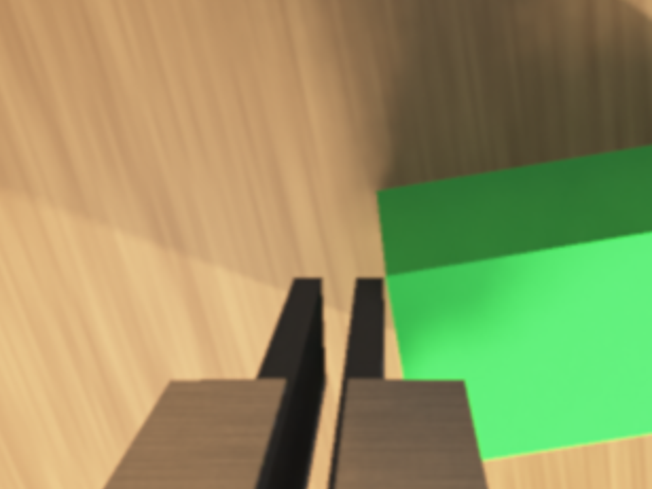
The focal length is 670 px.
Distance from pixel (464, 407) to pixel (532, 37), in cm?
10.6
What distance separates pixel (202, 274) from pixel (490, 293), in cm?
8.8
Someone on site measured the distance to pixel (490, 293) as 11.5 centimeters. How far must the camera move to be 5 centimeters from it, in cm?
6.5
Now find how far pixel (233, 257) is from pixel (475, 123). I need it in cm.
7.1
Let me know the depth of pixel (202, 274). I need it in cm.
17.9
